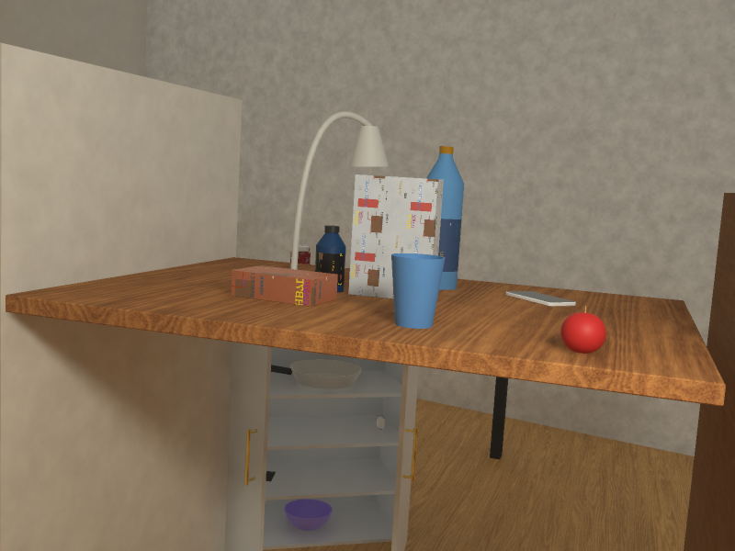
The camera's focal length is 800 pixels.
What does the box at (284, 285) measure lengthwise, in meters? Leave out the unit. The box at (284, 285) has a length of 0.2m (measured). 0.2
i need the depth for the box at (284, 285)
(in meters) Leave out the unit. 1.47
